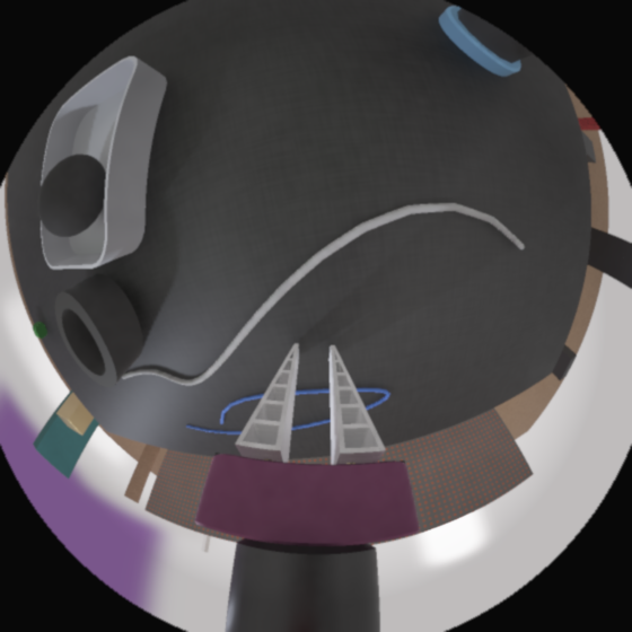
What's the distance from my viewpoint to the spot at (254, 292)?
14.6 centimetres
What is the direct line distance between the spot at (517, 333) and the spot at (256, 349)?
28.9 centimetres
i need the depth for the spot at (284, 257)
13.5 centimetres
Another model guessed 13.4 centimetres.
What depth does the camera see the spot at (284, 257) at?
13.5 centimetres
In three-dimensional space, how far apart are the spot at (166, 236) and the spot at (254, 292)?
8.3 centimetres
